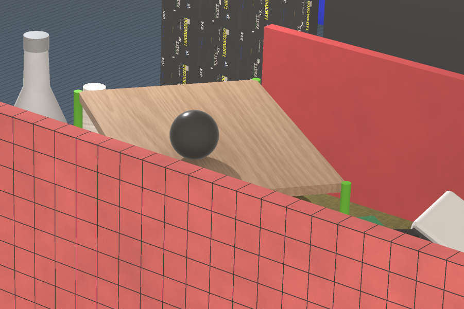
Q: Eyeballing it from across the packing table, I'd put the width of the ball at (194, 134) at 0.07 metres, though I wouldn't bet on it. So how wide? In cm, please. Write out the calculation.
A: Distance ~ 221.0 cm
Edge pixels: (176, 117), (211, 152)
Size in pixels = sqrt((211 - 176)**2 + (152 - 117)**2) = 49 px
Focal length ~ 1950 px
Physical size = distance * size in pixels / focal length = 221.0 * 49 / 1950 = 5.6 cm
